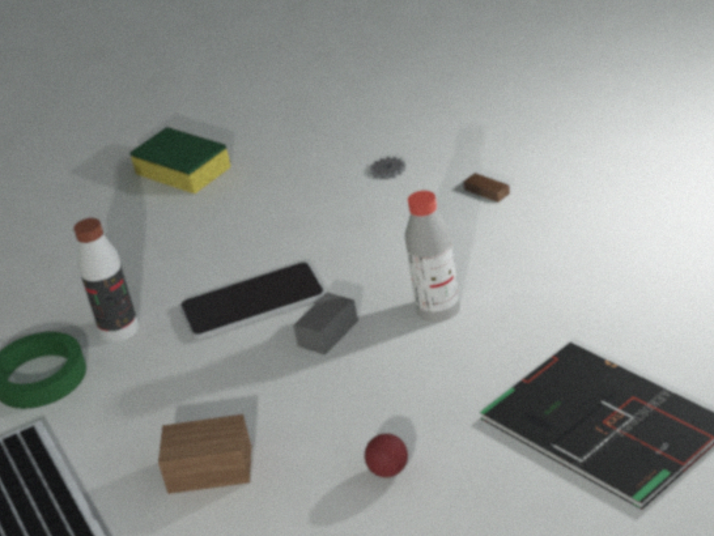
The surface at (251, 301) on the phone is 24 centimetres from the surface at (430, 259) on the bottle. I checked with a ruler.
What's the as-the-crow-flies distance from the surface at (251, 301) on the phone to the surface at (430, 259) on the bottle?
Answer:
24 centimetres
